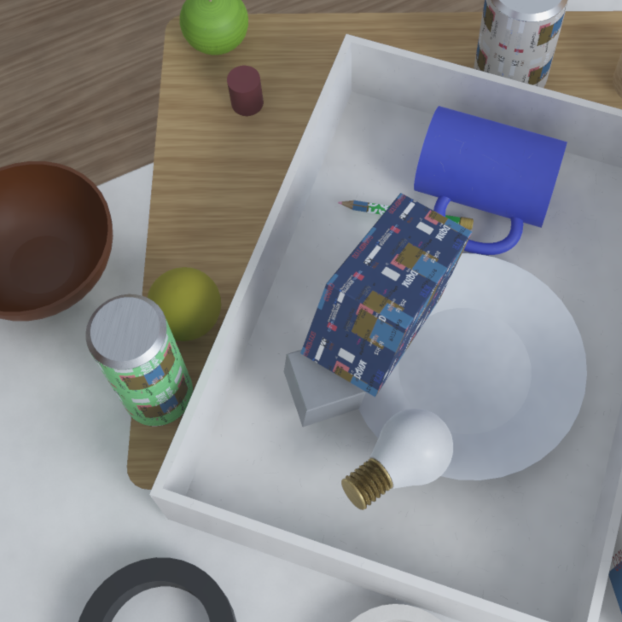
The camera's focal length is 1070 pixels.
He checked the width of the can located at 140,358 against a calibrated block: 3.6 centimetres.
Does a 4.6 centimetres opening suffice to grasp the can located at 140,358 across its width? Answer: Yes.
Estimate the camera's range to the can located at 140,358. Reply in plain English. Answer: The camera is 50.4 centimetres from the can located at 140,358.
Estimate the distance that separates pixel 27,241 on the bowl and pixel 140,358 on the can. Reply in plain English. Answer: I get 17.1 centimetres.
